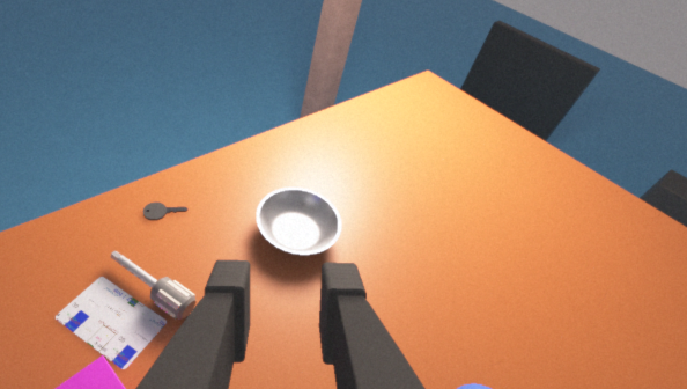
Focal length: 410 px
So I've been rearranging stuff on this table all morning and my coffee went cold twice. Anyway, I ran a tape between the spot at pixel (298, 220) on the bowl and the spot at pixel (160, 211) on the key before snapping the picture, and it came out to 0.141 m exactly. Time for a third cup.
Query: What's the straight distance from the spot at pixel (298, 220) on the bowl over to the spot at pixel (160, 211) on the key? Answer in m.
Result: 0.141 metres
